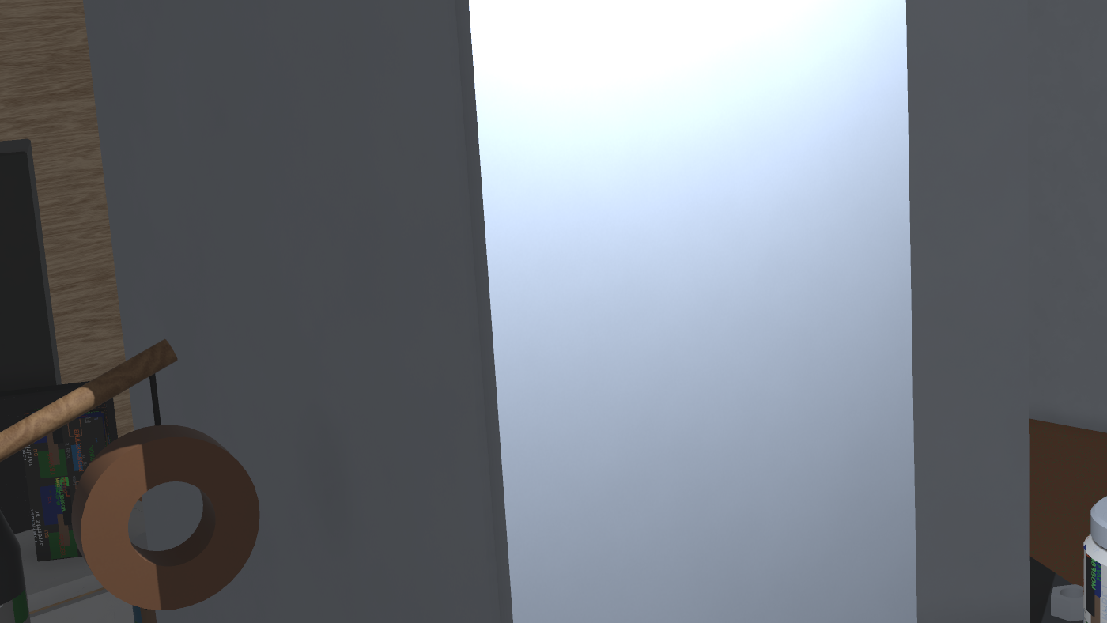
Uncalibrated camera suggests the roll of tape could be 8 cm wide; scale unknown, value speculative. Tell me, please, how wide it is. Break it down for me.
Distance from the camera ≈ 64.9 cm
Edges: (93, 574), (237, 459)
Apparent size = √((237 - 93)² + (574 - 459)²) = 184 px
Focal length ≈ 1790 px
Real size = distance from the camera × apparent size / focal length = 64.9 × 184 / 1790 = 6.7 cm
